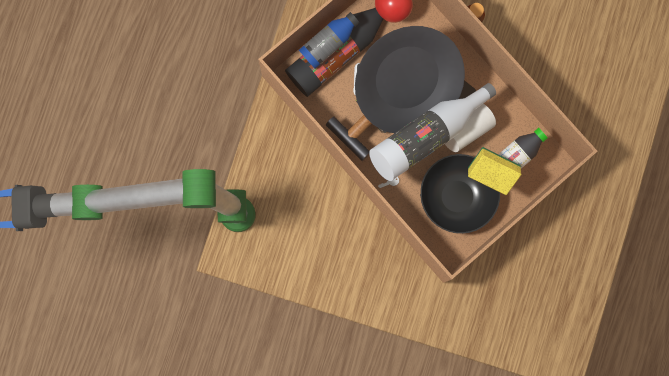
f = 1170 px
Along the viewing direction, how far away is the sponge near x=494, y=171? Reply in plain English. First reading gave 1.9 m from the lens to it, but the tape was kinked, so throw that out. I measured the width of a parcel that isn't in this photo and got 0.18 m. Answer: Along the camera's viewing axis, the sponge near x=494, y=171 is 2.39 m out.
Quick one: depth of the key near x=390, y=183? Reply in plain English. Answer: The camera sees the key near x=390, y=183 at a depth of 2.55 m.
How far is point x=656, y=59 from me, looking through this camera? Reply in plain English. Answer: Point x=656, y=59 is at a depth of 2.59 m.
